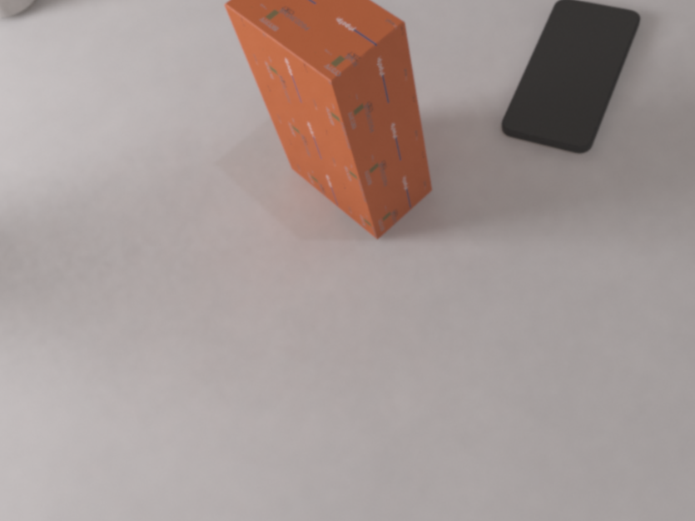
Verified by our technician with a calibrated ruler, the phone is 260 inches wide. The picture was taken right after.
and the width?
It looks closer to 3 inches, so I'd double-check that 260 inches.

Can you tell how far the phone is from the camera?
26.6 inches

